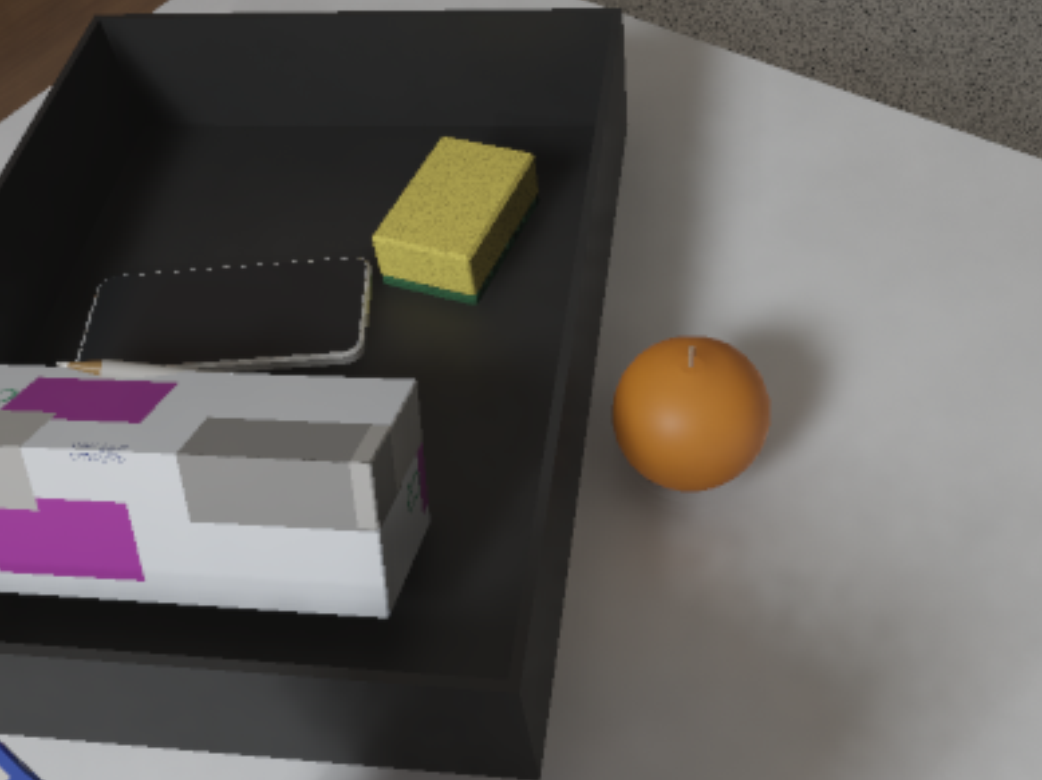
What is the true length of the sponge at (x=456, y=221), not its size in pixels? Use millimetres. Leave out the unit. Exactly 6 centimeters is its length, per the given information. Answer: 60
